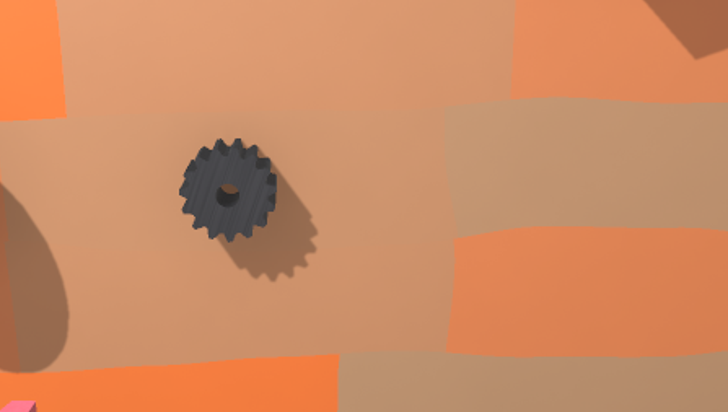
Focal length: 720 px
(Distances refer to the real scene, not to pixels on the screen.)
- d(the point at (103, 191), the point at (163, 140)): 3.5 centimetres
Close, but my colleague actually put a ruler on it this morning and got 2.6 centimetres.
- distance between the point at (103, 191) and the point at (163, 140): 2.6 centimetres
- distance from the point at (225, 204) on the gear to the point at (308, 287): 4.3 centimetres
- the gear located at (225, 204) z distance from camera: 21.3 centimetres
